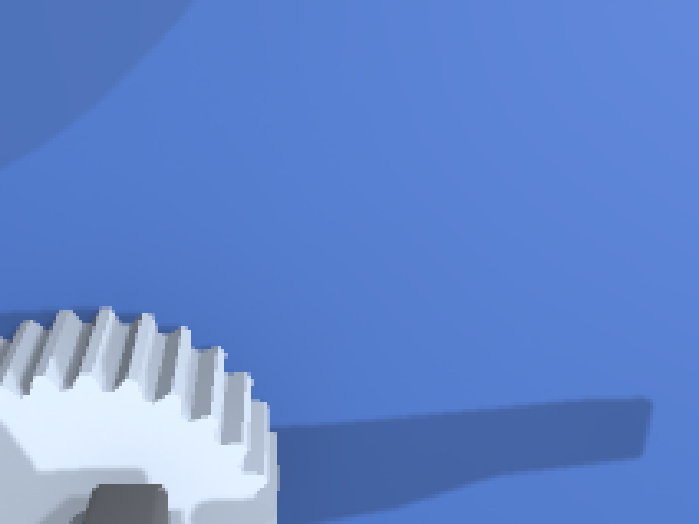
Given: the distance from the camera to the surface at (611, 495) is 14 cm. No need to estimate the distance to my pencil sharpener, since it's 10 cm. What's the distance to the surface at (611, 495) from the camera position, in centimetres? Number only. 14
